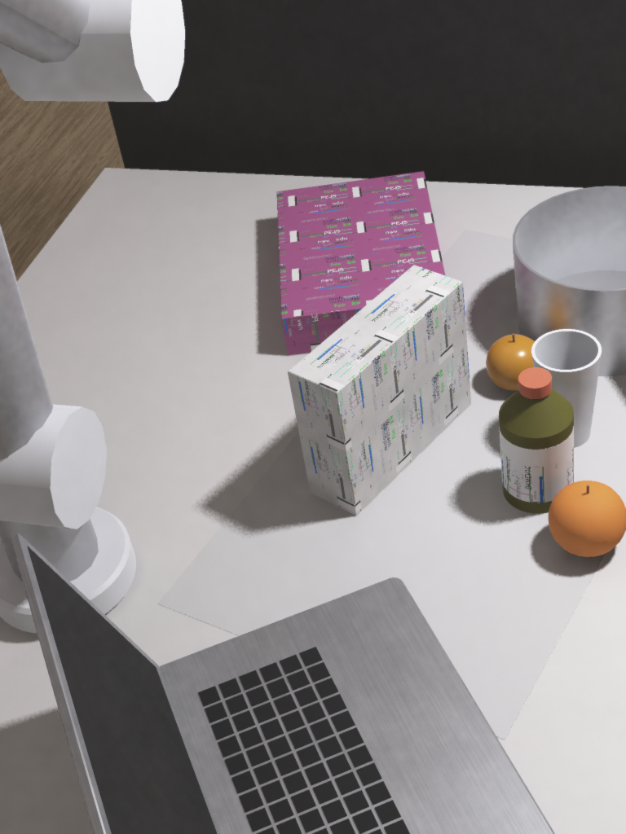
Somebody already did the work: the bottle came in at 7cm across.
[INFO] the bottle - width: 7cm.
